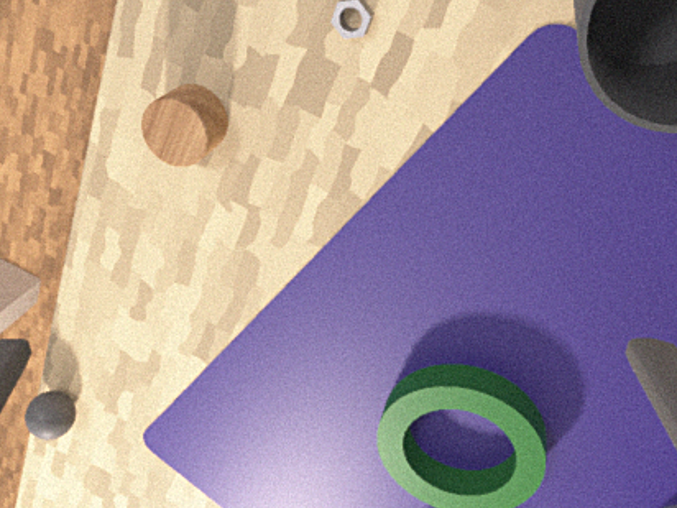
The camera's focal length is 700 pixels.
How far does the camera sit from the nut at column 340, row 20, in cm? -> 37.2 cm
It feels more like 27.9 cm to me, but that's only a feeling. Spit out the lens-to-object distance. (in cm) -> 37.2 cm
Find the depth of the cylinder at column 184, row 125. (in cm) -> 40.2 cm
